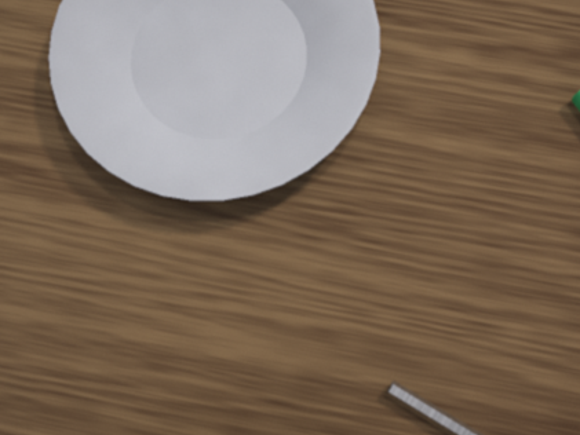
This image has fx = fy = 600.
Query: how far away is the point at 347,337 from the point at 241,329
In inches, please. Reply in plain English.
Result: That's roughly 1.7 inches.
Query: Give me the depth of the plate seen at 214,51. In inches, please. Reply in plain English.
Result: Approximately 10.7 inches.
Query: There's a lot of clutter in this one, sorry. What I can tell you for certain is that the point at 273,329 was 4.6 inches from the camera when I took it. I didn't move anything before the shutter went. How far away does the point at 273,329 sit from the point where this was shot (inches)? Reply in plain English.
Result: Using the given value, 4.6 inches.
